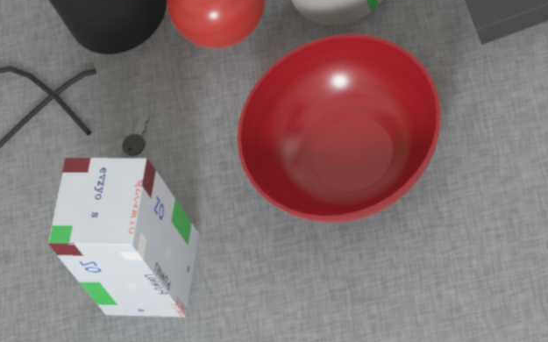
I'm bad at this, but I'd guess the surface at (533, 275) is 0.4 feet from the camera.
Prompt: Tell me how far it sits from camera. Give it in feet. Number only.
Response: 5.5

